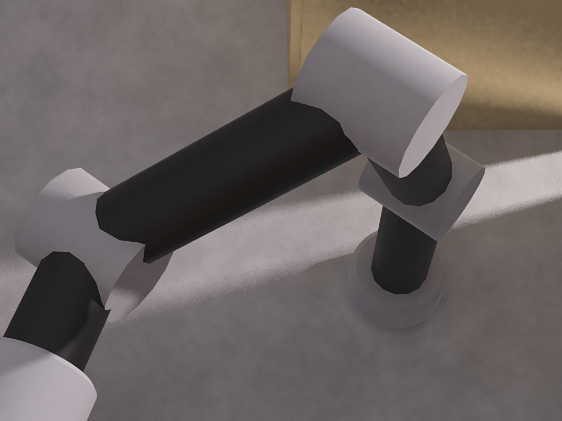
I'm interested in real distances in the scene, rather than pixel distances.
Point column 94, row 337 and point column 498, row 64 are 431 millimetres apart.
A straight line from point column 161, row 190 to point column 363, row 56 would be 117 millimetres long.
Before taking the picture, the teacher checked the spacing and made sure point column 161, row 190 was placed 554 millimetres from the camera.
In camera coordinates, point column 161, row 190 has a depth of 554 millimetres.
